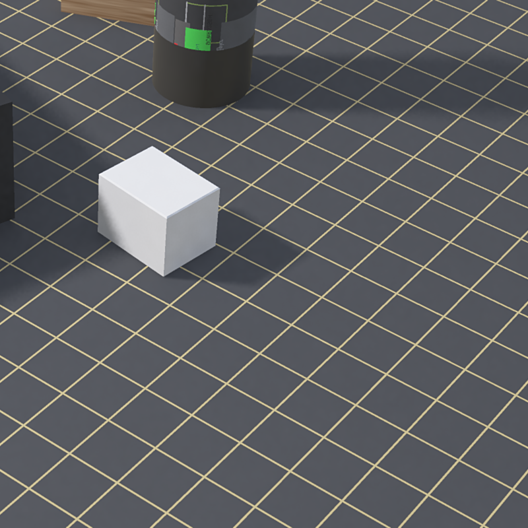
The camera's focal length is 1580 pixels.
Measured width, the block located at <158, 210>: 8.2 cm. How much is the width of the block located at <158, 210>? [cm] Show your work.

Actual span ≈ 8.2 cm (your figure)
No estimate is needed, so the answer is 8.2 cm.
